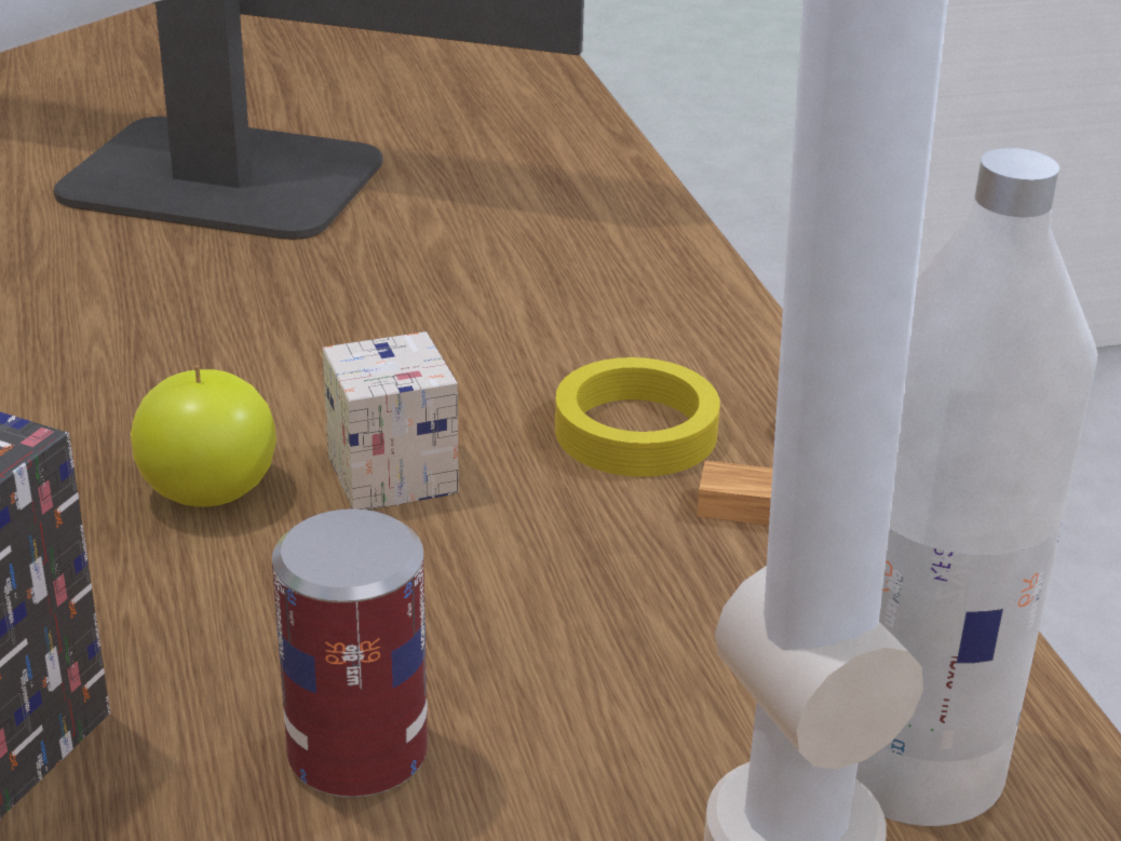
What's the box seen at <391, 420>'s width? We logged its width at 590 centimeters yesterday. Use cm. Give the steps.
590 centimeters can't be right, so I'll go by the picture.
Depth ≈ 98.9 cm
Edges: (328, 431), (457, 411)
Apparent span = √((457 - 328)² + (431 - 411)²) = 131 px
Focal length ≈ 1730 px
True span = depth × apparent span / focal length = 98.9 × 131 / 1730 = 7.5 cm
